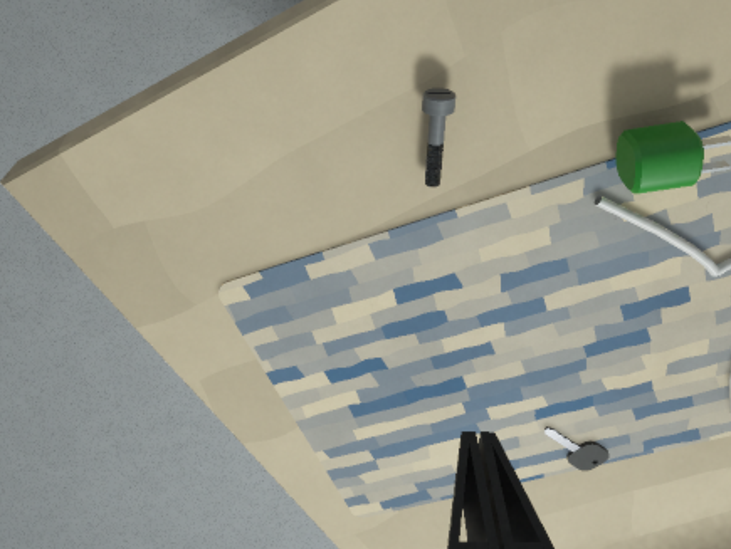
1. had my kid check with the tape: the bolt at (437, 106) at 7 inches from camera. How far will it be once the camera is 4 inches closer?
It works out to 3 inches.
